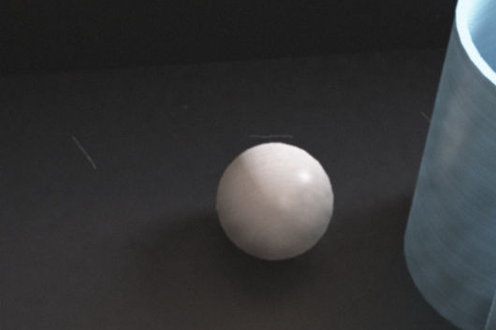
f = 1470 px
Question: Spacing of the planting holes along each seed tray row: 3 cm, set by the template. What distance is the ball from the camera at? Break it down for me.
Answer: Actual size ≈ 3.9 cm
Opposite edges: (234, 160), (316, 242)
Size in pixels = √((316 − 234)² + (242 − 160)²) = 116 px
Distance = focal length × actual size / size in pixels = 1470 × 3.9 / 116 = 49.4 cm
